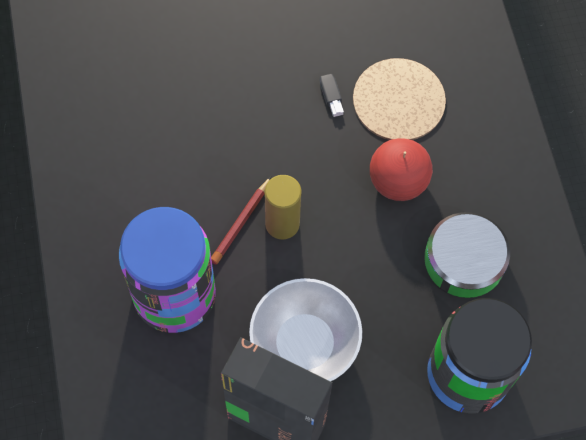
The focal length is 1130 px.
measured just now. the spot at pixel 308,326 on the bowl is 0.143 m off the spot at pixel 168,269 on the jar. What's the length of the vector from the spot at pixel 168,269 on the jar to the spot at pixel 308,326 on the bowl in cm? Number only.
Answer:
14.3
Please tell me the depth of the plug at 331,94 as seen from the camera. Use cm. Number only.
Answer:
94.8
